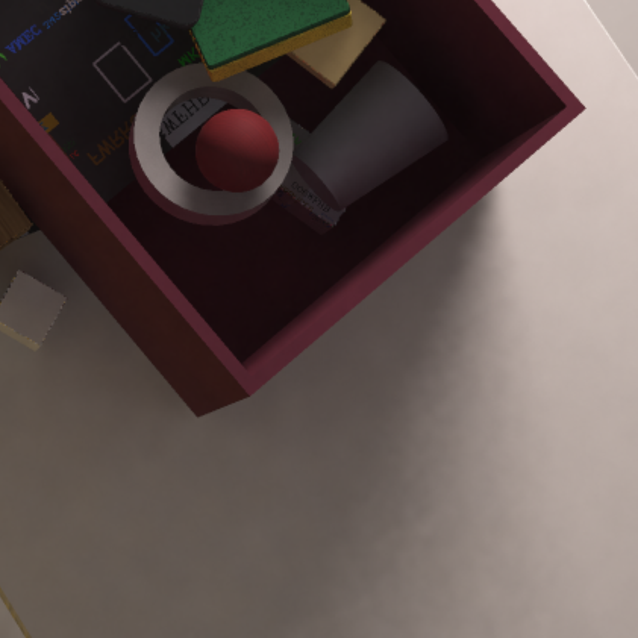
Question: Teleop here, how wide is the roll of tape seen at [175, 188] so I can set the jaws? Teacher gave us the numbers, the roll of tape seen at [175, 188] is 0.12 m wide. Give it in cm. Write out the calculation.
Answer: Real size ~ 12.0 cm (given)
There's nothing to calculate: the width is 12.0 cm.
